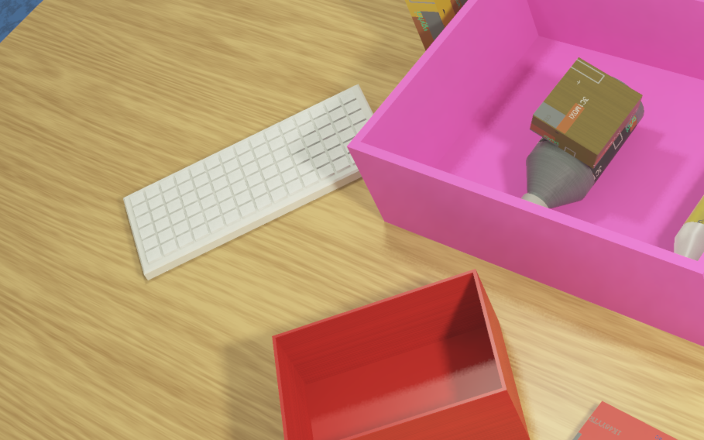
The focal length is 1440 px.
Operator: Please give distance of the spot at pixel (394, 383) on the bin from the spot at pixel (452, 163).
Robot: 0.28 metres
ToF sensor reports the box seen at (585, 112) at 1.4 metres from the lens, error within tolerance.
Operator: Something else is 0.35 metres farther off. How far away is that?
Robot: 1.75 metres
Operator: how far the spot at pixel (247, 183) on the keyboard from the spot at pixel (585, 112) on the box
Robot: 0.41 metres
